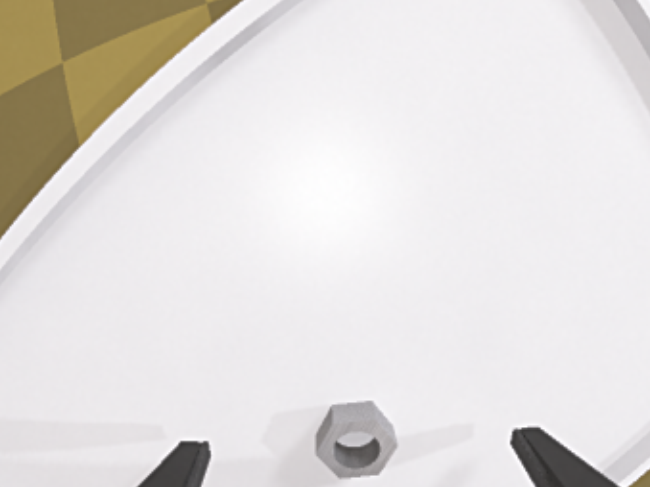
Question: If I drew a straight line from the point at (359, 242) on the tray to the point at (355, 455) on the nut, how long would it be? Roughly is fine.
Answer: 0.06 m.

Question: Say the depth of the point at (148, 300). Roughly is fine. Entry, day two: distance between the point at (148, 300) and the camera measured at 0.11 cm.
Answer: 0.11 cm can't be right. It looks like about 0.11 m.

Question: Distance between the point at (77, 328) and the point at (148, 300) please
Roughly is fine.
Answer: 0.03 m.

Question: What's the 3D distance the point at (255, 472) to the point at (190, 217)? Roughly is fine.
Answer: 0.08 m.

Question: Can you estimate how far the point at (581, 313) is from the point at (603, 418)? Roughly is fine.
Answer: 0.04 m.

